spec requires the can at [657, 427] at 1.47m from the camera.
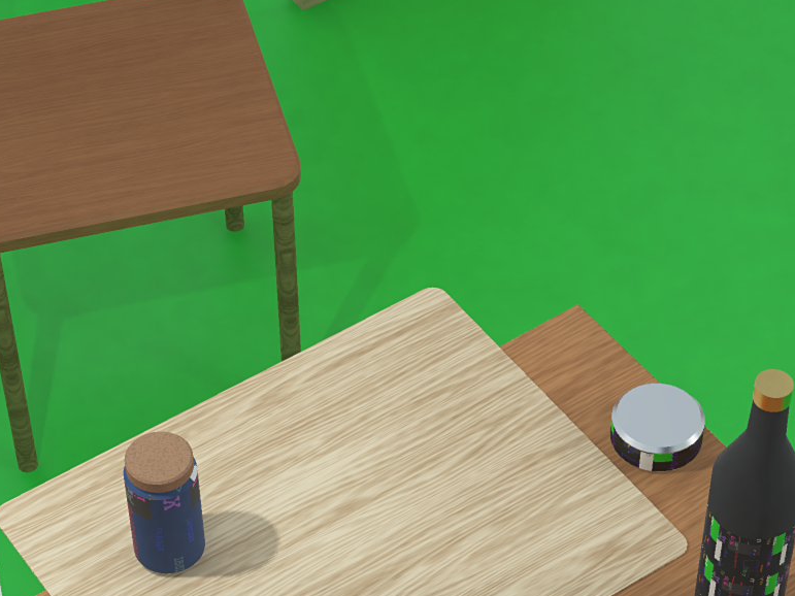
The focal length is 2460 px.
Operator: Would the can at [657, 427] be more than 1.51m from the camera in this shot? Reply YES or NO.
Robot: YES.
